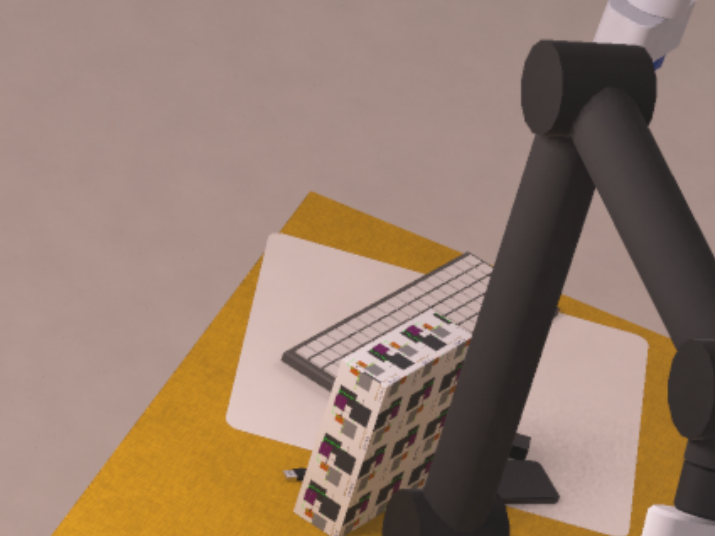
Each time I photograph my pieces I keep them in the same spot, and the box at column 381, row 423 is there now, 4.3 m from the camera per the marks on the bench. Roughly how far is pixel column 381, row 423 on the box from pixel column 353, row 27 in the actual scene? 2.4 m
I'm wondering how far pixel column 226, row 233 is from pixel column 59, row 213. 0.21 m
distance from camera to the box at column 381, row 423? 4.3 m
